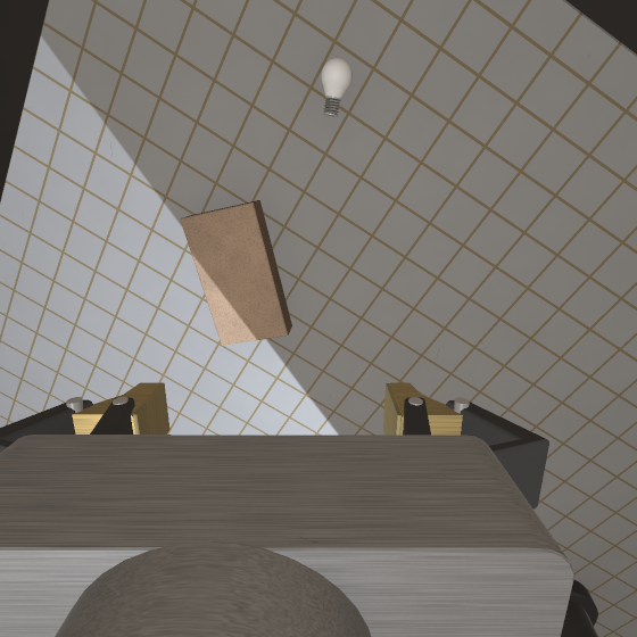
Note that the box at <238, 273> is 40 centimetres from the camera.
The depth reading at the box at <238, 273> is 40 centimetres.
